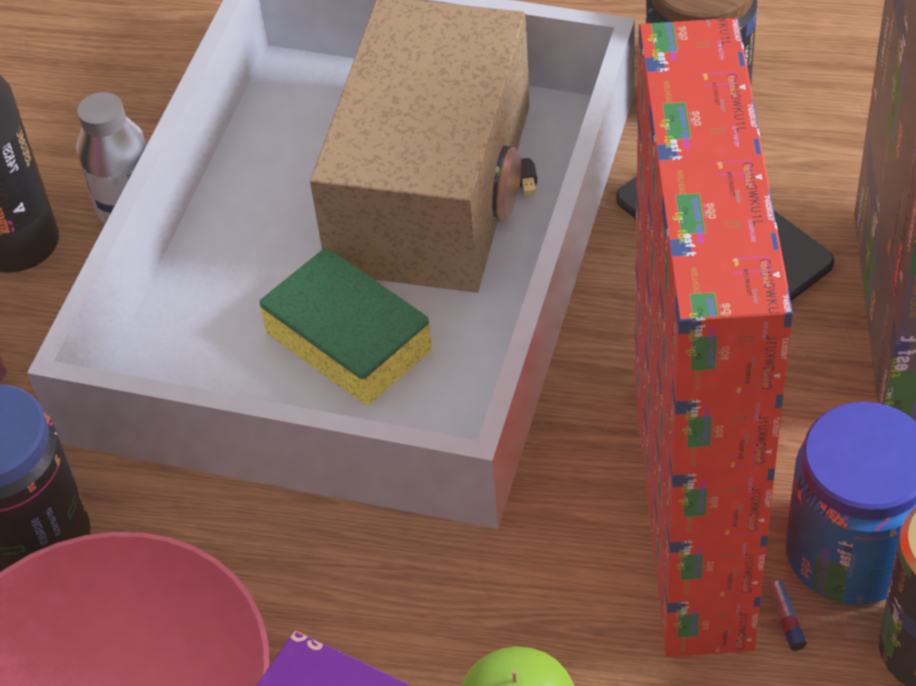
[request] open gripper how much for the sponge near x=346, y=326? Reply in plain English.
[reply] About 7.2 centimeters.
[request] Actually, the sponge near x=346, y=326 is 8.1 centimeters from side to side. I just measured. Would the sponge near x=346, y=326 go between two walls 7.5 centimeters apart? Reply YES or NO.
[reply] NO
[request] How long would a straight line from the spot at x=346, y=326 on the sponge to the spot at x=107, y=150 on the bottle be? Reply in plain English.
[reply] I get 23.5 centimeters.
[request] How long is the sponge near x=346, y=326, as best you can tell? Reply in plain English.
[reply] 11.8 centimeters end to end.
